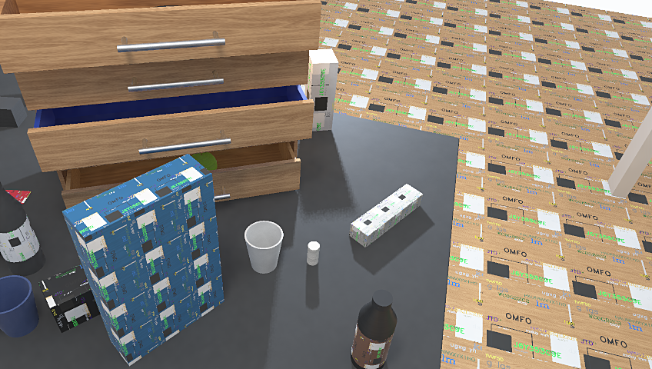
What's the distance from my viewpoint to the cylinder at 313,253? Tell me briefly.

The scene depth at the cylinder at 313,253 is 38.3in.

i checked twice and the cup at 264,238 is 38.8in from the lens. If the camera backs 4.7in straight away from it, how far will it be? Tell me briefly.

It works out to 43.5in.

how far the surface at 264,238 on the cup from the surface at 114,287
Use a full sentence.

Between the surface at 264,238 on the cup and the surface at 114,287, the distance is 13.3in.

